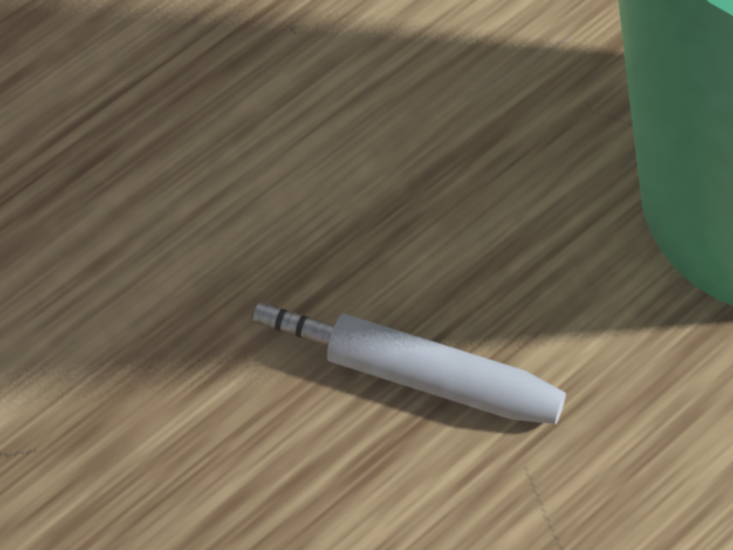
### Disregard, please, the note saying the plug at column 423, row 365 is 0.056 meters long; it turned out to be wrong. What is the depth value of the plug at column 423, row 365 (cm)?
25.3 cm.

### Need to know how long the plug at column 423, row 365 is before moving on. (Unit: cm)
5.1 cm.

